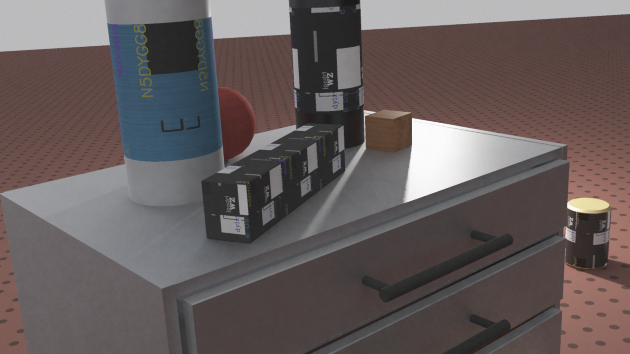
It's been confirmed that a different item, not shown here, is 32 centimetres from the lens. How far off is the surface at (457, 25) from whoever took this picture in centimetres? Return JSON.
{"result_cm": 549.6}
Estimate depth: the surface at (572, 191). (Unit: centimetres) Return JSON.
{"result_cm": 170.7}
